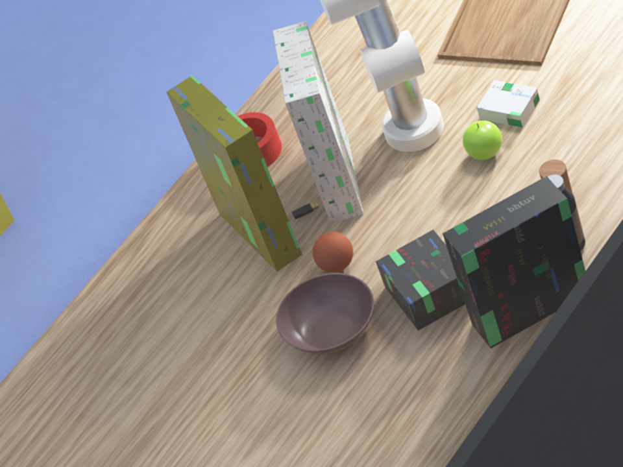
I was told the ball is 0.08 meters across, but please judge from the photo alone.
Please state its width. 0.06 meters
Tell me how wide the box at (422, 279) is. 0.11 meters
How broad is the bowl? 0.15 meters
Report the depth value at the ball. 3.25 meters
